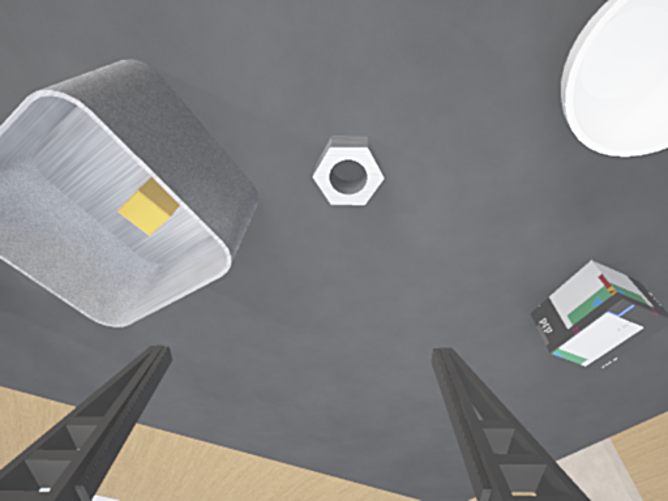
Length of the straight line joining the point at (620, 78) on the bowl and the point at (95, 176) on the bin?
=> ~33.4 cm
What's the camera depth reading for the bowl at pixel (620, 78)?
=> Approximately 19.7 cm.
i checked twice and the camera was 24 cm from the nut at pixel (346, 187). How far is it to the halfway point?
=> Going by the figure you gave, it's 12 cm.
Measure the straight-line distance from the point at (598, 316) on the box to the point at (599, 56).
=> 17 cm
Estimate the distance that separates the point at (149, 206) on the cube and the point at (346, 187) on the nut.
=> It comes to 13.1 cm.
